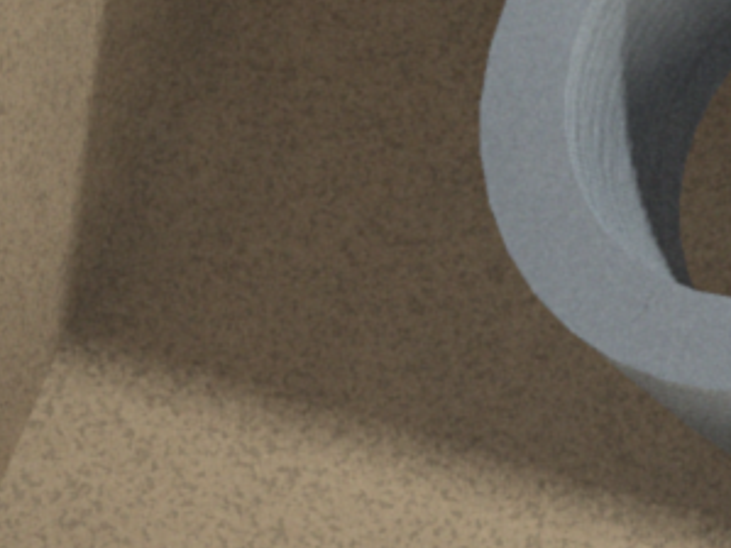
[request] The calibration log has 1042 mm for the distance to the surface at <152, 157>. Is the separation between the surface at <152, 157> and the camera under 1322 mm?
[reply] Yes.
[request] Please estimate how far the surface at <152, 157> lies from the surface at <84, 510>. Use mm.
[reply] Around 100 mm.
